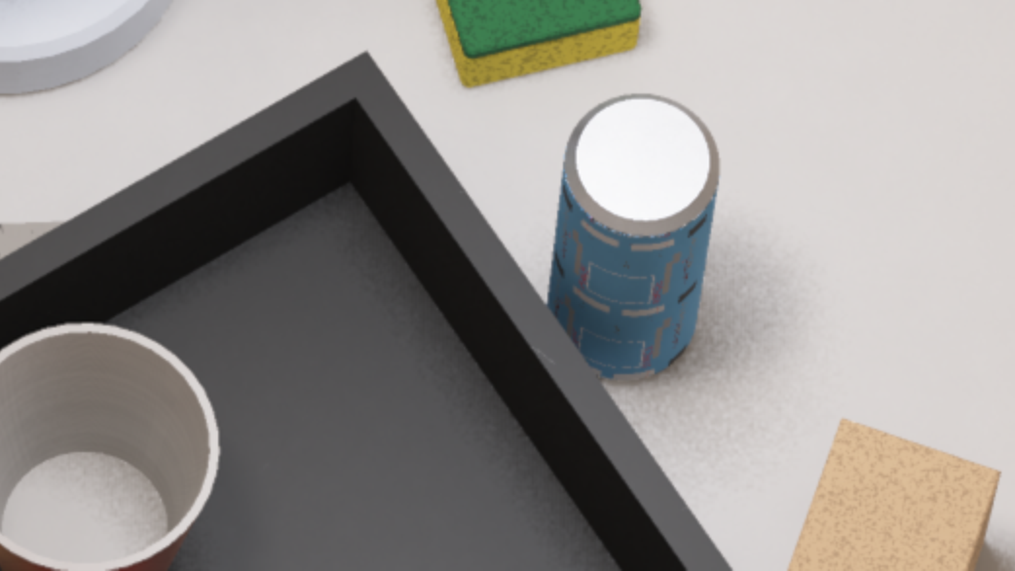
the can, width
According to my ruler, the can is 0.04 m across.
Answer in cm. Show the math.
Physical size ~ 4.0 cm (from the question)
No estimate is needed, so the answer is 4.0 cm.
